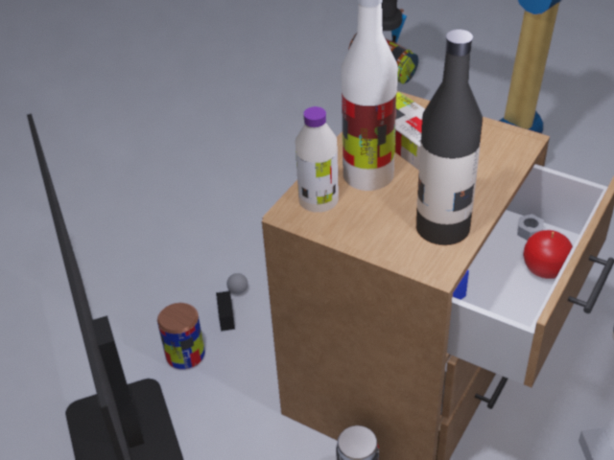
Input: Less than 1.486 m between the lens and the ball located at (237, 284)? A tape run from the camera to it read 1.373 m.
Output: yes
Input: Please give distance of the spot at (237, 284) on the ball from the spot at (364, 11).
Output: 0.597 m
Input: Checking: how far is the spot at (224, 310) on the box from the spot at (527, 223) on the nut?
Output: 0.469 m
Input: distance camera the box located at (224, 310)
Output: 1.329 m
